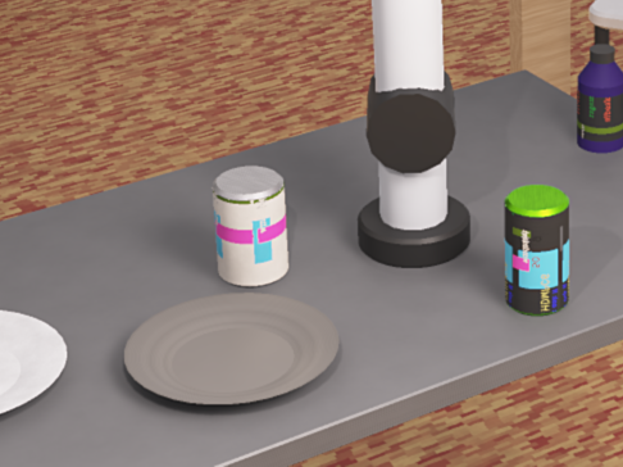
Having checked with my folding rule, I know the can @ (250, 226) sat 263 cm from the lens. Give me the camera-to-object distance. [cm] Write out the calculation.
Distance ≈ 263.0 cm, as given
There's nothing to calculate: the depth is 263.0 cm.
